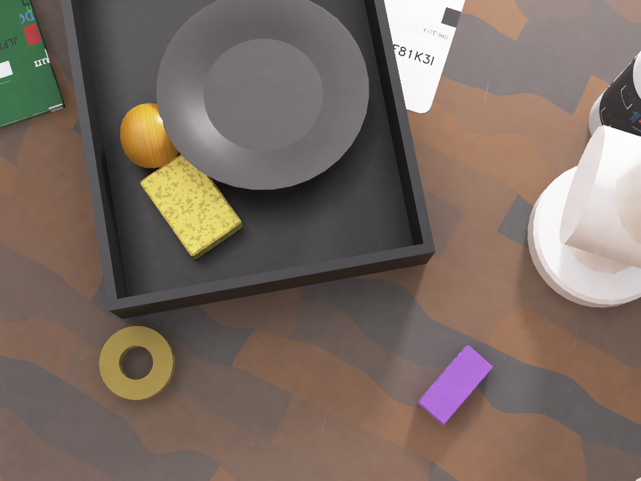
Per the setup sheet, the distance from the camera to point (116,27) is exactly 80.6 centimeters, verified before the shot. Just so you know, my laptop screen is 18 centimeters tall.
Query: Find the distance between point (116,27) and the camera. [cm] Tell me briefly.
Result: According to the information above, 80.6 cm.
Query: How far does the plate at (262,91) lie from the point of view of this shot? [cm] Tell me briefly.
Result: Depth: 76.8 cm.
